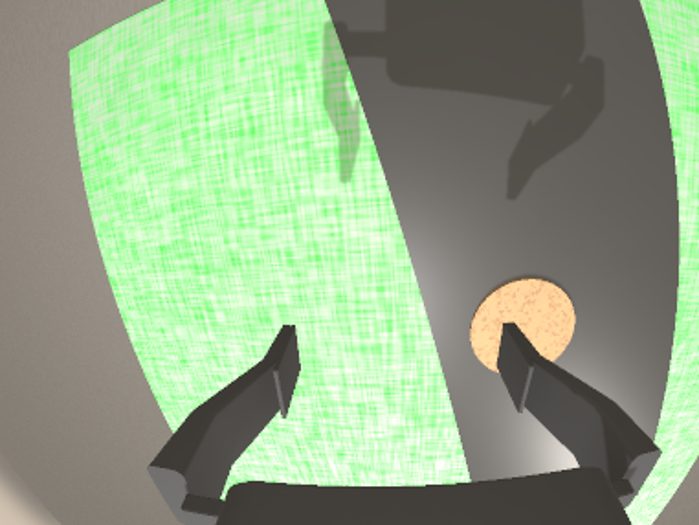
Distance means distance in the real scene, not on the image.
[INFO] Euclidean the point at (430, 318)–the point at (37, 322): 208 cm
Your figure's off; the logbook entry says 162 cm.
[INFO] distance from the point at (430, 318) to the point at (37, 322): 162 cm
